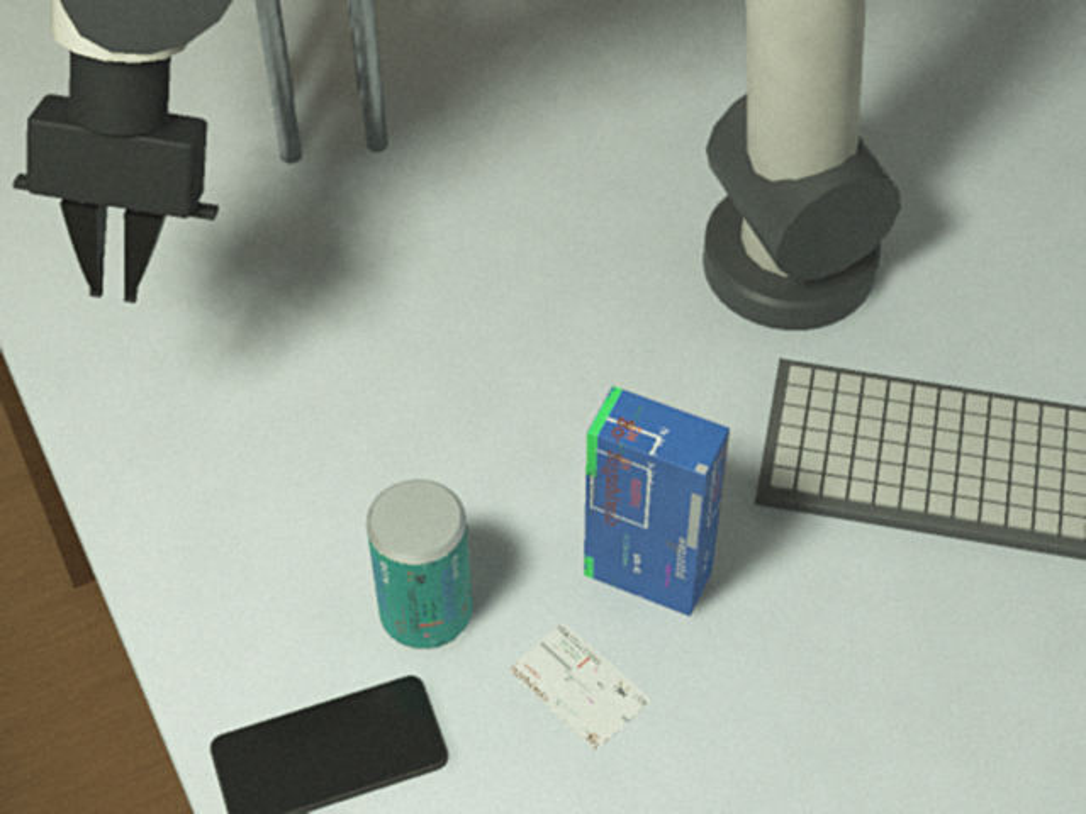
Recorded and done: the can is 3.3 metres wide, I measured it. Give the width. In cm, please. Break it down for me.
3.3 metres can't be right, so I'll go by the picture.
Distance: about 128.6 cm
Opposite edges: (373, 567), (469, 561)
Size in the image = sqrt((469 - 373)^2 + (567 - 561)^2) = 96 px
Focal length: about 1950 px
Physical size = distance * size in the image / focal length = 128.6 * 96 / 1950 = 6.3 cm
